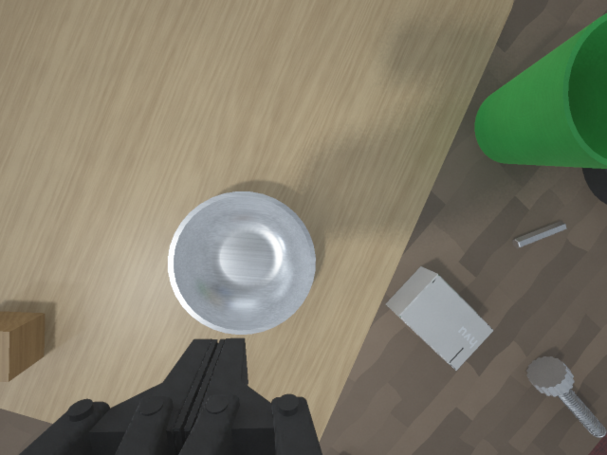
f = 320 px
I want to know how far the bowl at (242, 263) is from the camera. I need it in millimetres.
228 millimetres
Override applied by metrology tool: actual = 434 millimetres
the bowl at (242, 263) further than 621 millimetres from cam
nope
